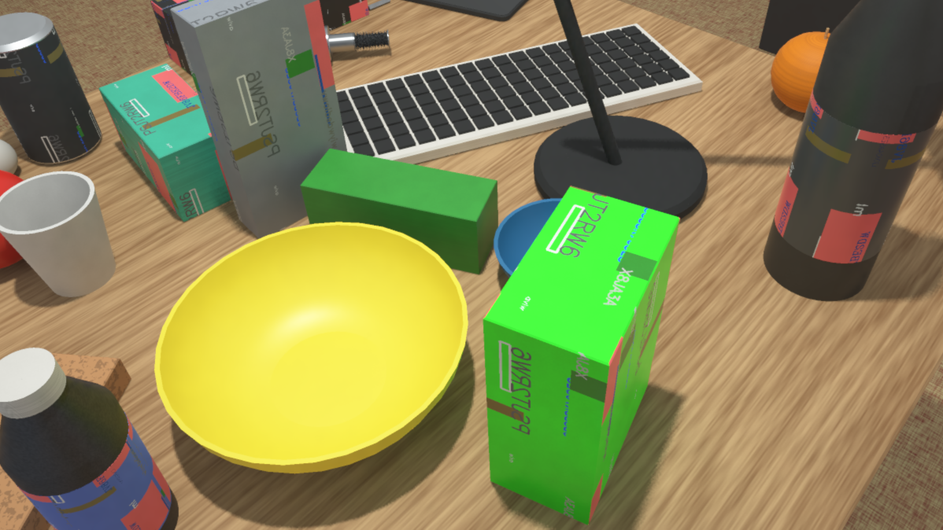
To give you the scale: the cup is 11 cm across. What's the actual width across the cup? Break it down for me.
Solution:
True size = 11.0 cm (given)
Answer: 11.0 cm
